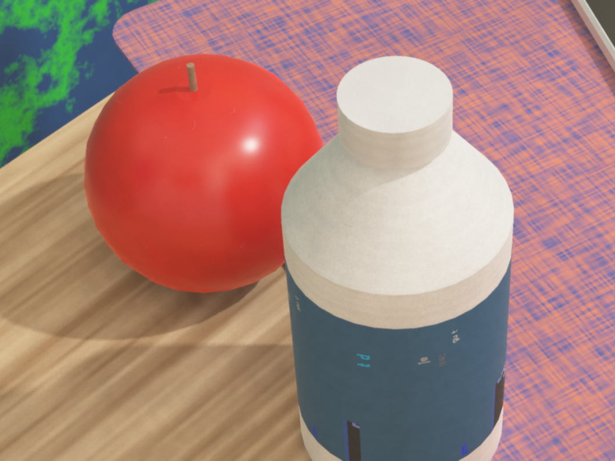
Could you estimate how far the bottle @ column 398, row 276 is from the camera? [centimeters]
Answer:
42.5
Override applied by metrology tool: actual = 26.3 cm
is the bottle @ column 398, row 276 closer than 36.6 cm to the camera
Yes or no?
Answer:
yes
